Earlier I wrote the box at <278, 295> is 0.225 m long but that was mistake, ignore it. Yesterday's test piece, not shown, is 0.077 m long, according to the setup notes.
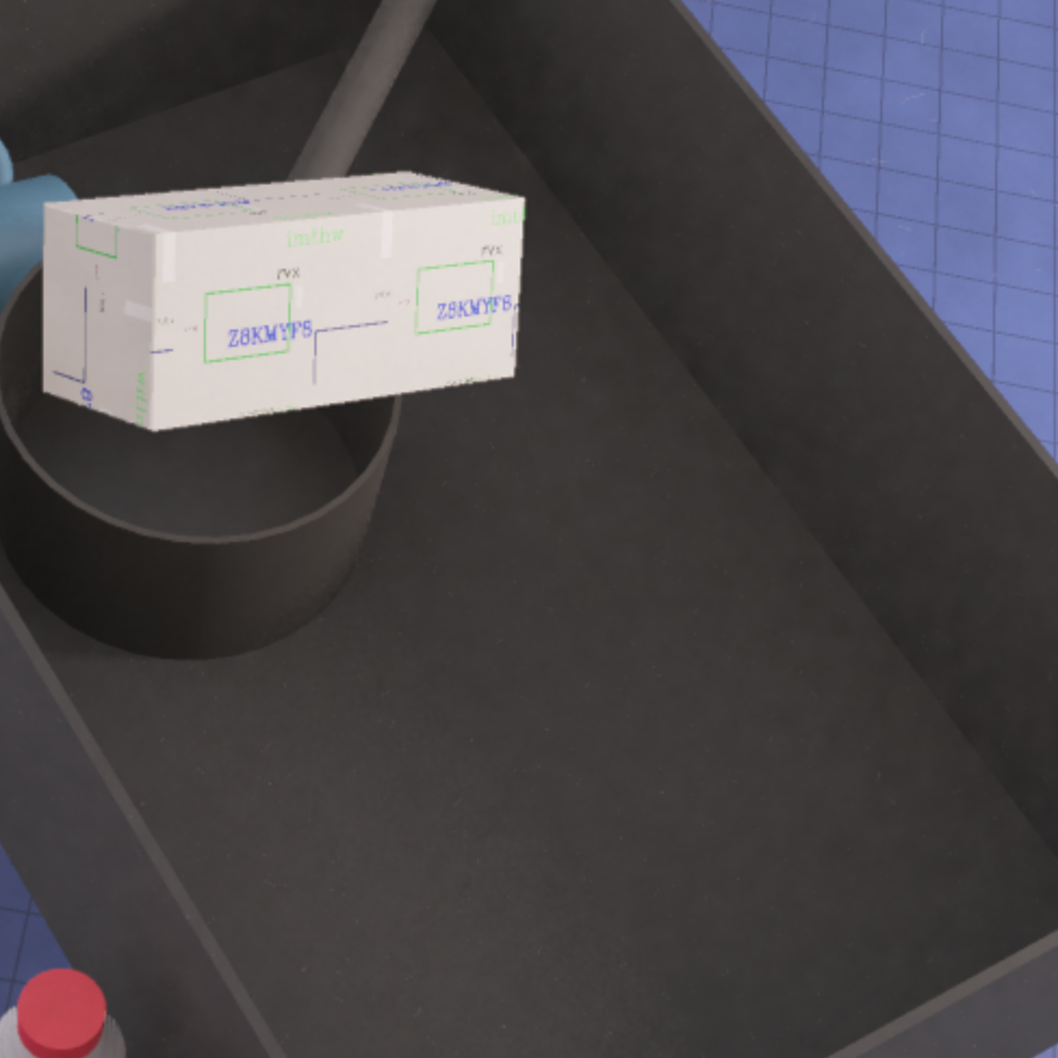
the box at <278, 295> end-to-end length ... 0.193 m.
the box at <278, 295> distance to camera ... 1.048 m.
